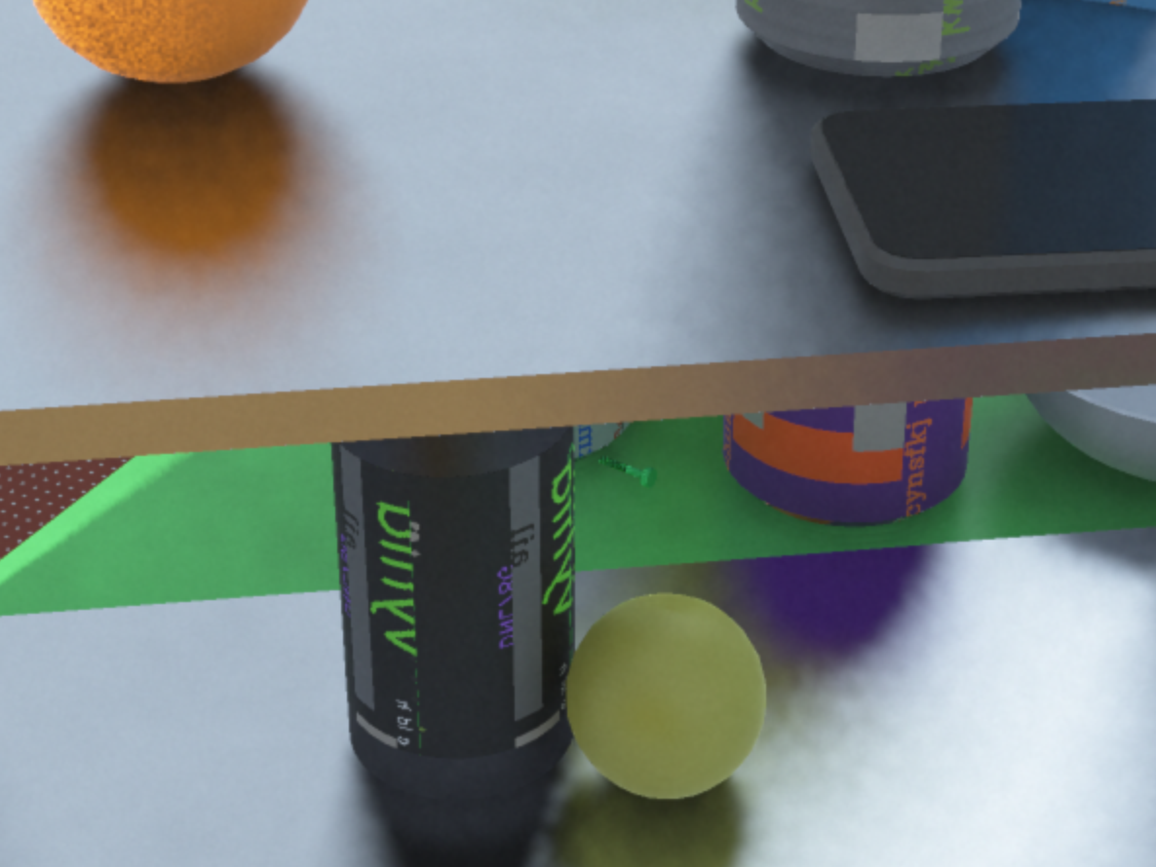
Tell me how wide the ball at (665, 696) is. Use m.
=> I'd say 0.055 metres.
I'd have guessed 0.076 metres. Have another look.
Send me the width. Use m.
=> It's about 0.055 metres across.
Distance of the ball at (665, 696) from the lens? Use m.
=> Approximately 0.594 metres.
